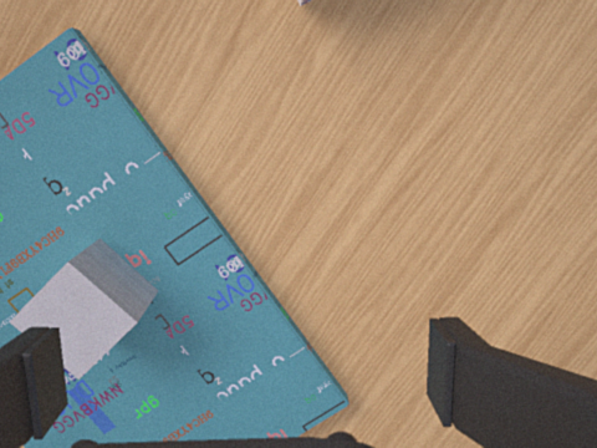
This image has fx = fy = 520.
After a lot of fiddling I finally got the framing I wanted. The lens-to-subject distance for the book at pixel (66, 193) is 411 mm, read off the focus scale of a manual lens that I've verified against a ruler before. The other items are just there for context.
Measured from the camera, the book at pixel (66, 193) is 411 mm away.
